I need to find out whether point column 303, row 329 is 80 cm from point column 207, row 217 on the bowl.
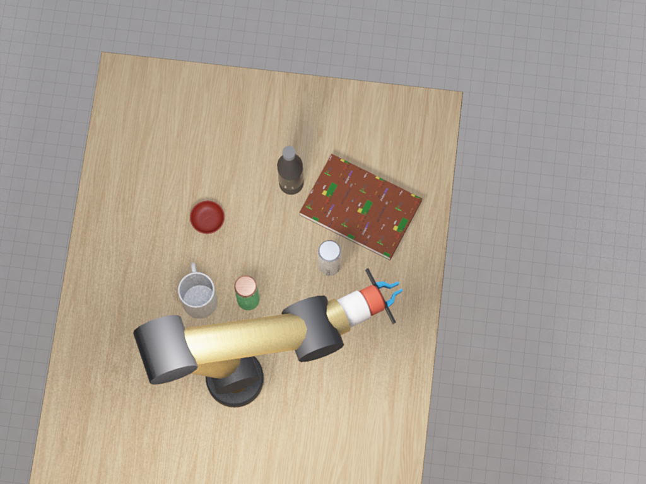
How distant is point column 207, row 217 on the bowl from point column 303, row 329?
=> 61 cm
